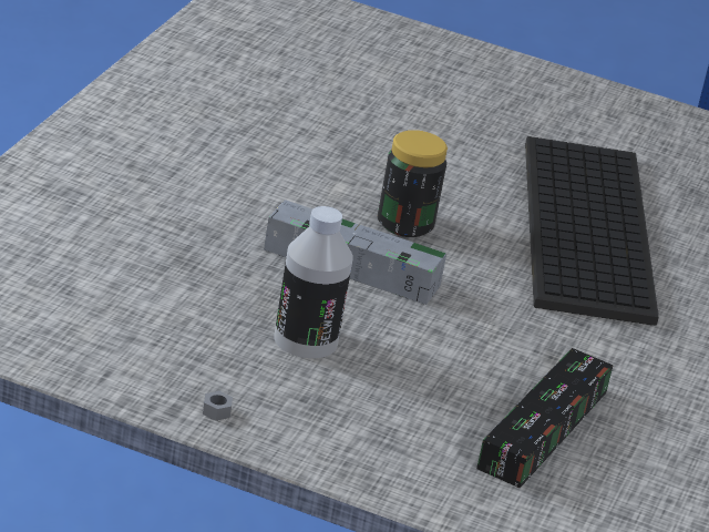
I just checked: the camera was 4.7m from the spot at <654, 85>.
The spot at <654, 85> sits 4.7m from the camera.
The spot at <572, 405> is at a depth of 2.11m.
